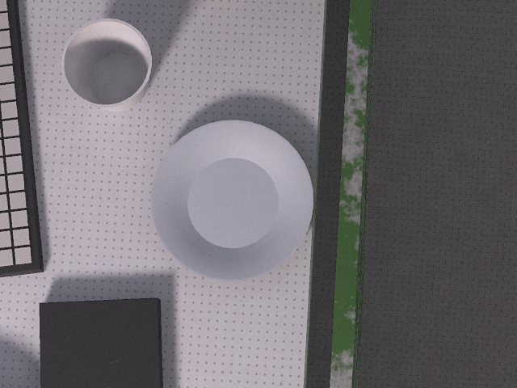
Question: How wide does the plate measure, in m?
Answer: About 0.16 meters

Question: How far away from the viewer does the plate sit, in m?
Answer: About 1.81 meters

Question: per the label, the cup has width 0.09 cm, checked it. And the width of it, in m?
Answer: I think there's been a mix-up: it looks like 0.09 meters, not 0.09 cm.

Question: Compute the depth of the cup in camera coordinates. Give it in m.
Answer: About 1.84 meters

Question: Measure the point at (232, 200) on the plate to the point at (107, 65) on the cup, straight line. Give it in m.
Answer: About 0.19 meters

